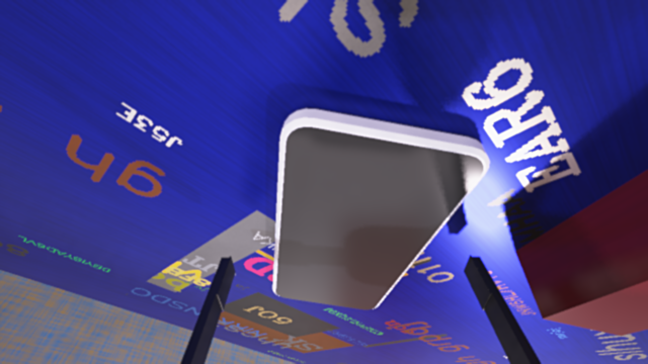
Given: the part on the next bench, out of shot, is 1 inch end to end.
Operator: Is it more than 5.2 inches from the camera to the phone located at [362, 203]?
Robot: No.
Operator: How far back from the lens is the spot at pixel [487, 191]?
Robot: 4.5 inches.
